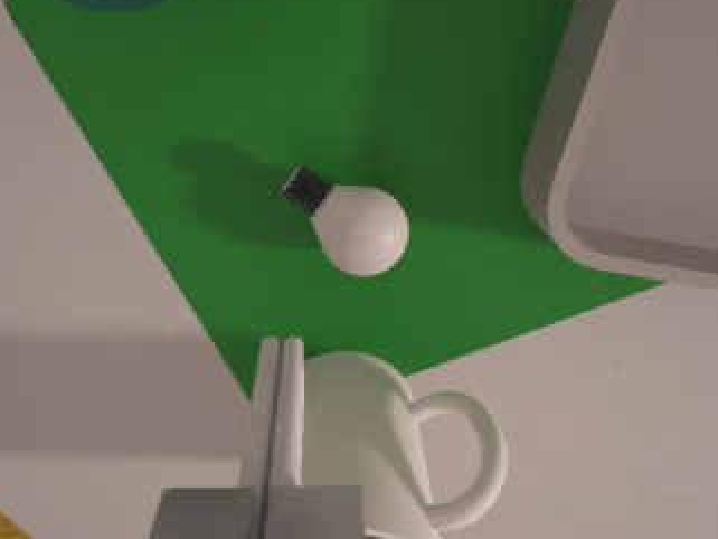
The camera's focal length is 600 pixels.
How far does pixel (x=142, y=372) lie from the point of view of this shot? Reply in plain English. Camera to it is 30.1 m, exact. That 30.1 m doesn't fit this picture. I'd estimate 30.1 centimeters.
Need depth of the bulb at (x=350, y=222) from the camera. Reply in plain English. About 23.7 centimeters from the camera.
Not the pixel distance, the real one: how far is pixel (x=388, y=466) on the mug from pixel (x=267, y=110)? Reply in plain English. Just about 15.3 centimeters.
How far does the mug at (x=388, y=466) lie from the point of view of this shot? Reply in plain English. Approximately 22.8 centimeters.
